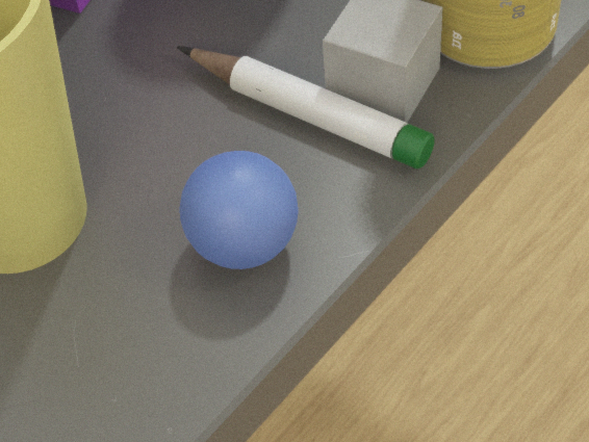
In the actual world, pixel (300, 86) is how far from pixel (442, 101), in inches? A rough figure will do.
Approximately 2 inches.
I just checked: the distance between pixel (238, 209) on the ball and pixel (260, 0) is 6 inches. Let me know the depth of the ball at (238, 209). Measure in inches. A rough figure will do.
Approximately 16 inches.
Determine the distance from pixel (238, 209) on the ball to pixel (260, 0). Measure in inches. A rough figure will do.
6 inches.
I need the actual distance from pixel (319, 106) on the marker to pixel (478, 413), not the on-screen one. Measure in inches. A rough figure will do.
Approximately 30 inches.
